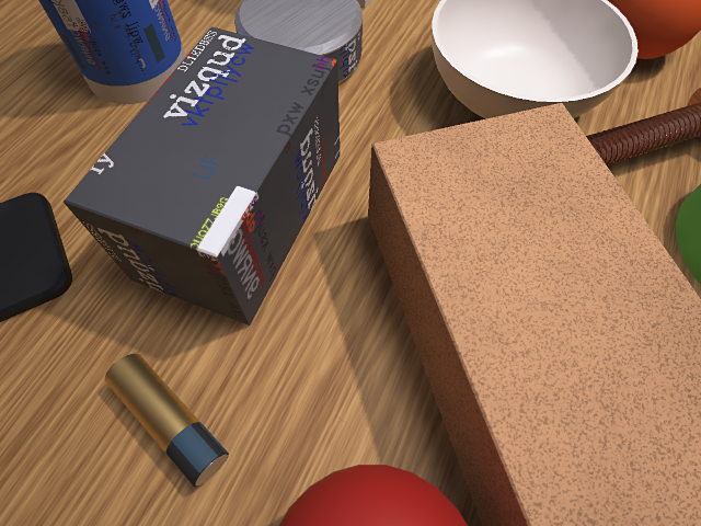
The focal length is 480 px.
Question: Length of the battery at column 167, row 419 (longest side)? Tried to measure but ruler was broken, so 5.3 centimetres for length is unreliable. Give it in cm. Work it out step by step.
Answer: Depth ≈ 21.1 cm
Opposite edges: (118, 360), (214, 473)
Span in pixels = √((214 − 118)² + (473 − 360)²) = 148 px
Actual span = depth × span in pixels ÷ focal length = 21.1 × 148 ÷ 480 = 6.5 cm
